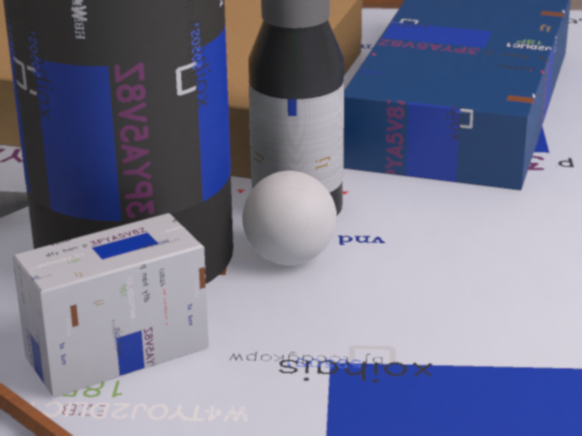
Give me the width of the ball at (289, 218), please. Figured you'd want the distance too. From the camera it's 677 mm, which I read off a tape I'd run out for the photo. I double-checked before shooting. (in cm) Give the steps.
Distance ≈ 67.7 cm, as given
Edge pixels: (256, 251), (322, 185)
Apparent size = sqrt((322 - 256)^2 + (251 - 185)^2) = 93 px
Focal length ≈ 1320 px
Physical size = distance * apparent size / focal length = 67.7 * 93 / 1320 = 4.8 cm
